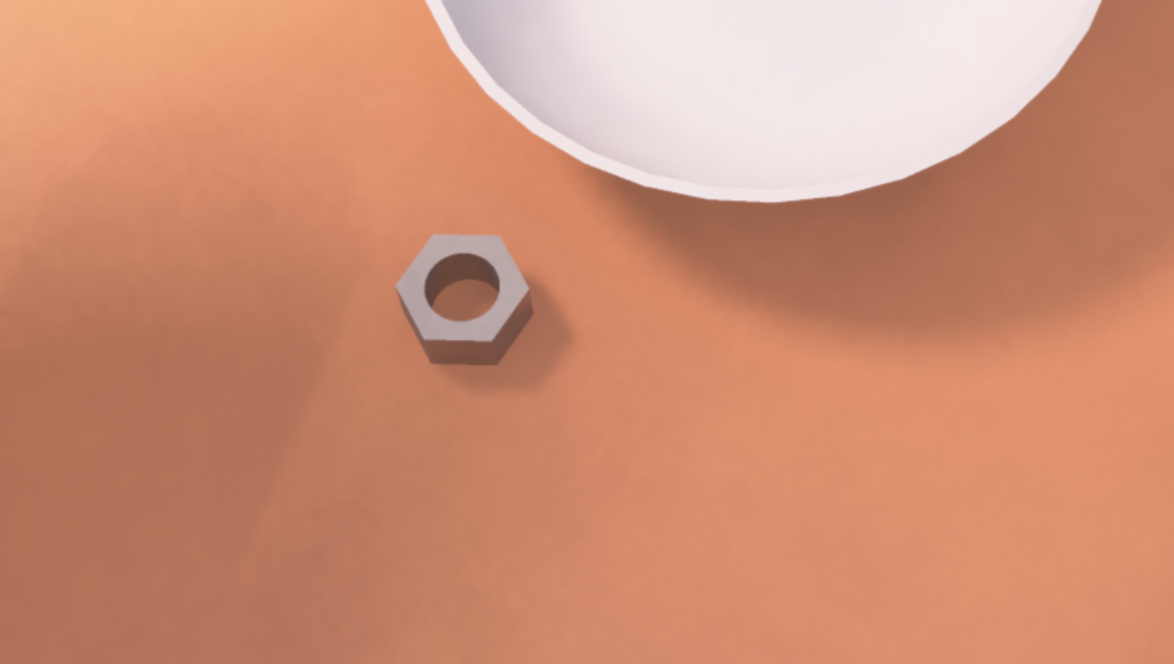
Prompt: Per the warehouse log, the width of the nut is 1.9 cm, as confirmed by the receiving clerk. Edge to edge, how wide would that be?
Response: 1.9 cm.

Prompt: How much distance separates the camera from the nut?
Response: 40.2 cm.

